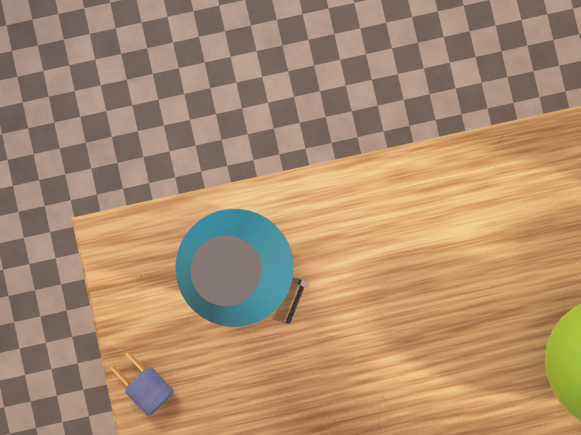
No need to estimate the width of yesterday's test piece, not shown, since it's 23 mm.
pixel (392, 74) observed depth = 1362 mm
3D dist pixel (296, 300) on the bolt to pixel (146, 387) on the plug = 107 mm
